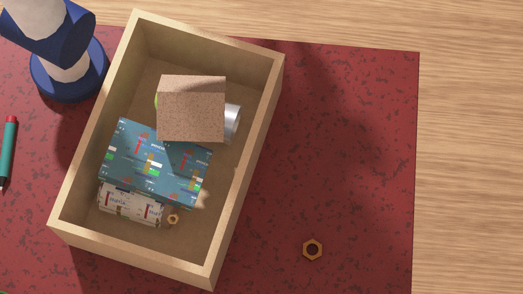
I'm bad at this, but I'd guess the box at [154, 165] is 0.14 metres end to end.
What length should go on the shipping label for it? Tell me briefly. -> The true length of the box at [154, 165], not its pixel size, is 0.16 metres.
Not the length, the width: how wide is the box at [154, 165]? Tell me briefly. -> Edge to edge, the box at [154, 165] spans 0.09 metres.
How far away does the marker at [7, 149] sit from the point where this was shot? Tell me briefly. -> The depth of the marker at [7, 149] is 1.49 metres.
